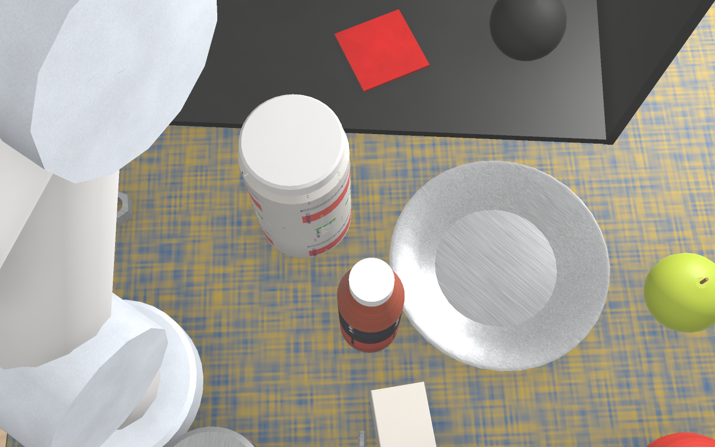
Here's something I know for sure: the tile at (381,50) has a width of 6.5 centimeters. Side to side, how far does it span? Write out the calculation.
Physical size = 6.5 cm (as stated)
Answer: 6.5 cm
